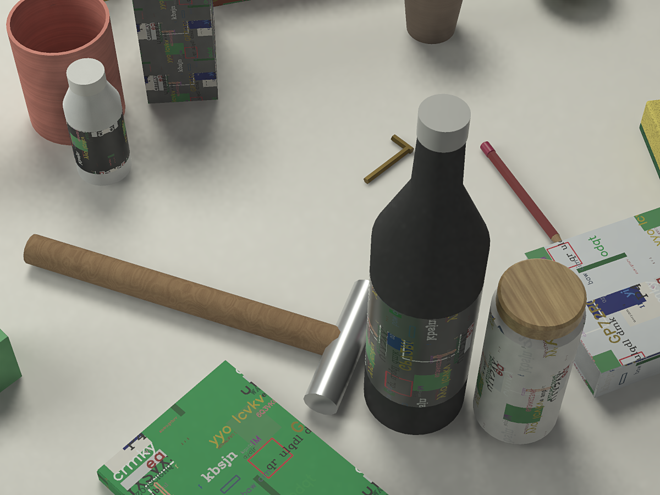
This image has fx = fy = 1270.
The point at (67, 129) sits 43 in from the camera.
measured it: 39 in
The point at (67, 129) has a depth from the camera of 39 in.
